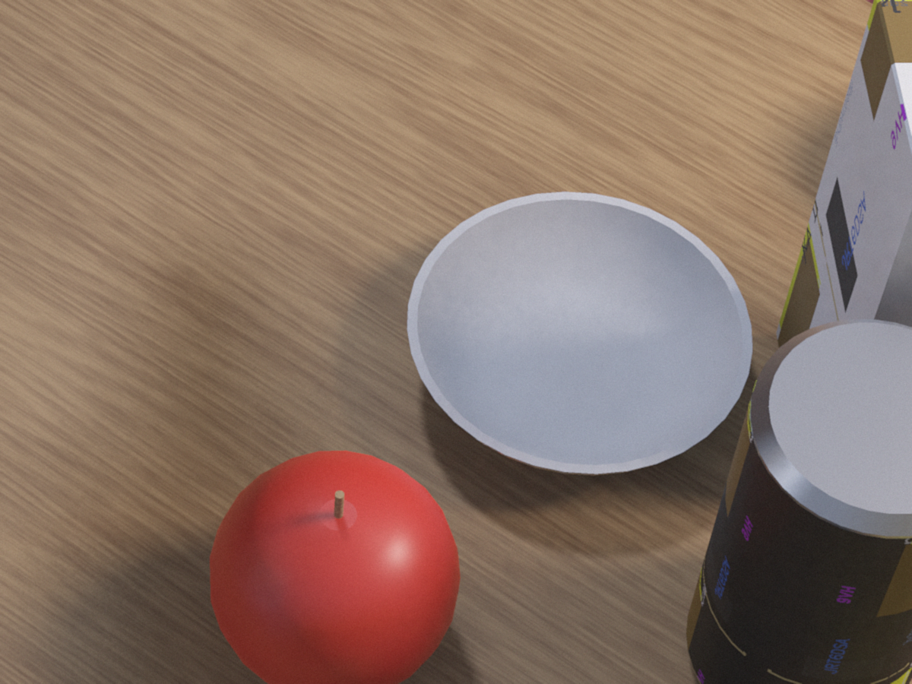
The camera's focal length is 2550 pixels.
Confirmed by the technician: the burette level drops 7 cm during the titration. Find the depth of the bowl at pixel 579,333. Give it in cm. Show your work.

Real size ≈ 10.4 cm
Edge pixels: (410, 299), (749, 367)
Apparent size = √((749 - 410)² + (367 - 299)²) = 346 px
Distance = focal length · real size / apparent size = 2550 · 10.4 / 346 = 76.6 cm
